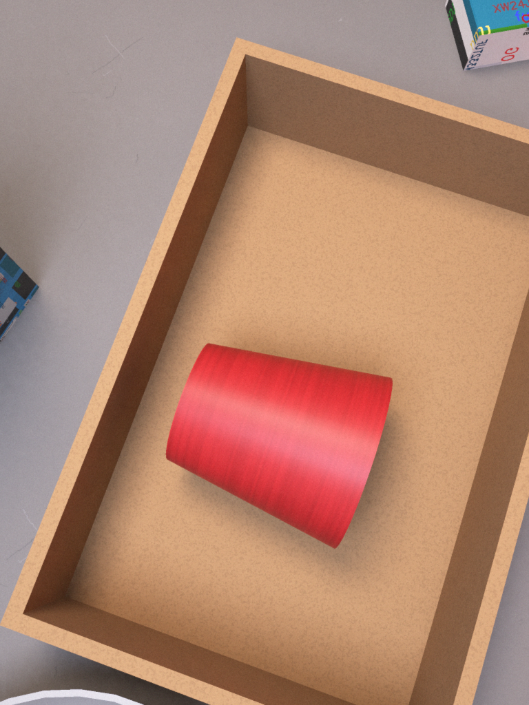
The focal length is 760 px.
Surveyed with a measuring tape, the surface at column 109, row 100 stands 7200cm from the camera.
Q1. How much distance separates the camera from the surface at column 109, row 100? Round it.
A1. That 7200cm doesn't fit this picture. I'd estimate 46cm.

